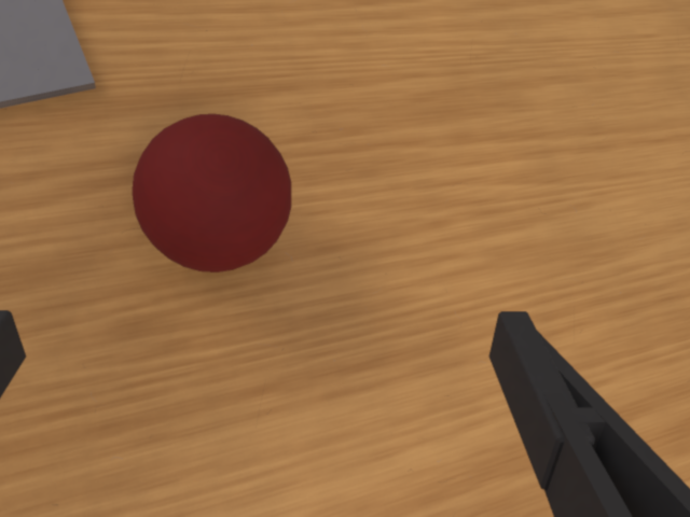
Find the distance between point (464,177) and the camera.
13 in
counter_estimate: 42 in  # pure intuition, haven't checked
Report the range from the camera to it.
13 in
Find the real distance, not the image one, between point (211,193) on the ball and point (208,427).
4 in
